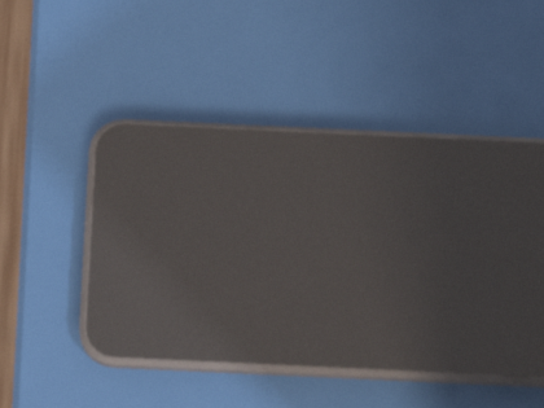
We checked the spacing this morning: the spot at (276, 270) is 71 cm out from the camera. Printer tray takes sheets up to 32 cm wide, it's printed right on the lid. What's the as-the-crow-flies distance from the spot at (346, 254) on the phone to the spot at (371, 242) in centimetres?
0.9
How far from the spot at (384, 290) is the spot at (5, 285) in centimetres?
75
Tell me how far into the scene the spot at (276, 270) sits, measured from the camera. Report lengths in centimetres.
71
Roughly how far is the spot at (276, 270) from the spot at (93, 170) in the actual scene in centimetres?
6.8
